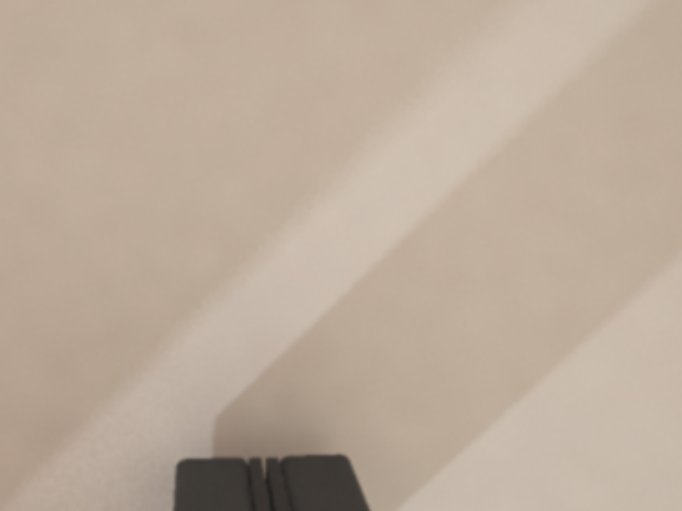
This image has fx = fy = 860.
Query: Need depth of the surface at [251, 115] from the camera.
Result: roughly 13.8 cm
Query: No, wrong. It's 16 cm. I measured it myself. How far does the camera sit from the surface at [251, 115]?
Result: 16 cm
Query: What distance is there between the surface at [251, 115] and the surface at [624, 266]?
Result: roughly 8.2 cm
